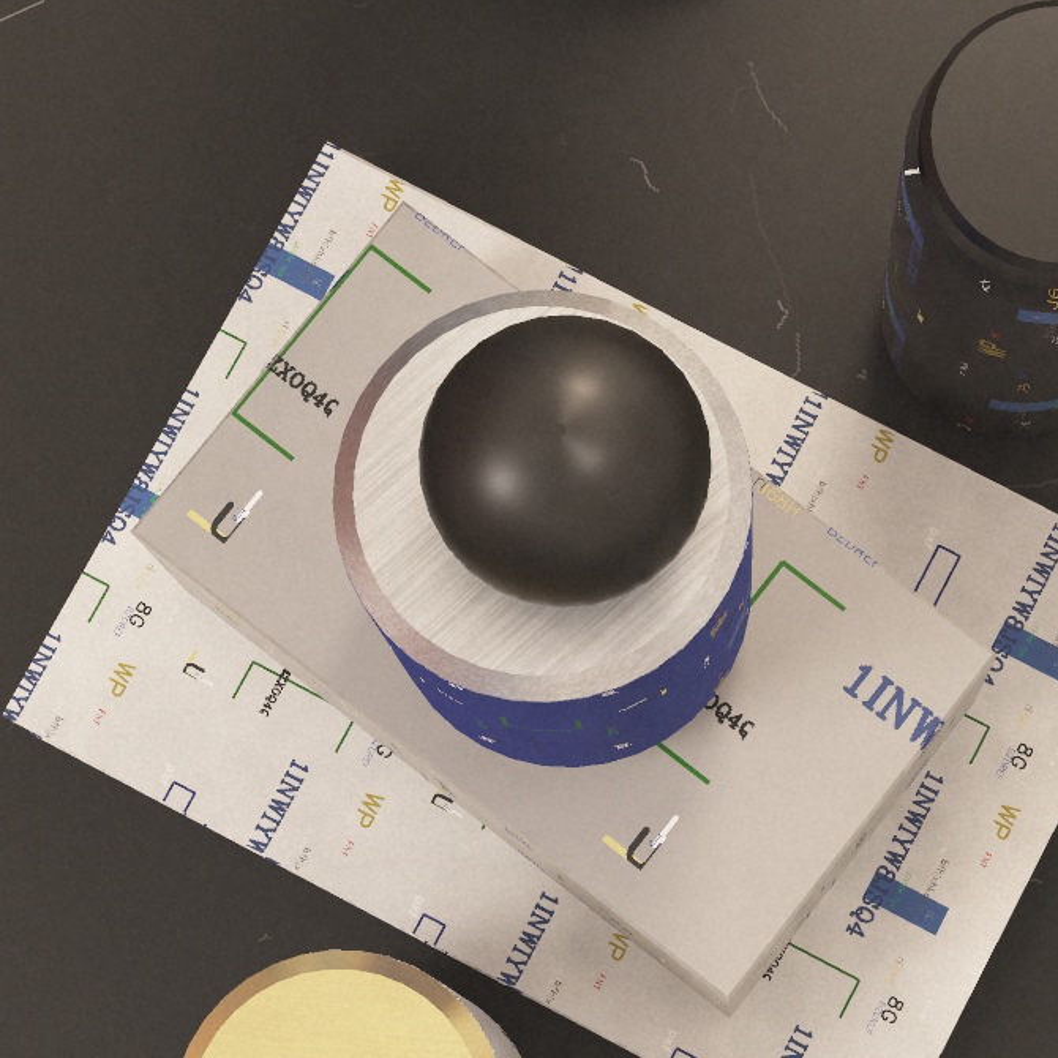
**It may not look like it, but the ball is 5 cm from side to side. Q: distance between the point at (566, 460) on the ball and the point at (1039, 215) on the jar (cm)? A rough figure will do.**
17 cm

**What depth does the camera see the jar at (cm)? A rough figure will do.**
74 cm

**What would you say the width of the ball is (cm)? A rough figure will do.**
5 cm

